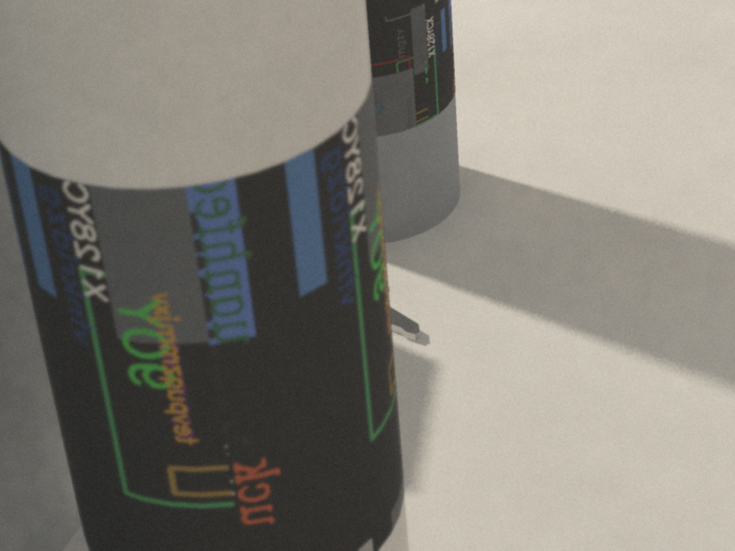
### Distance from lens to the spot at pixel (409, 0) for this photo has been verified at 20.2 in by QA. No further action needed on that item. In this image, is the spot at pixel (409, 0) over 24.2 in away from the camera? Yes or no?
no

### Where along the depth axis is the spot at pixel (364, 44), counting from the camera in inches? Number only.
13.1

